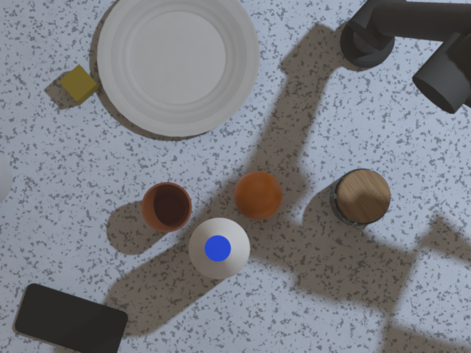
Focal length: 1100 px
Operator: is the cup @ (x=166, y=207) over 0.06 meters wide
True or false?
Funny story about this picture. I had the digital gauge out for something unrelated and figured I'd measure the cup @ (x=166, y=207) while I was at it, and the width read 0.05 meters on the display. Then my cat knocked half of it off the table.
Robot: False.
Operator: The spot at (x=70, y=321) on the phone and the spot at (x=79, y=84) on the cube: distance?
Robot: Approx. 0.24 meters.
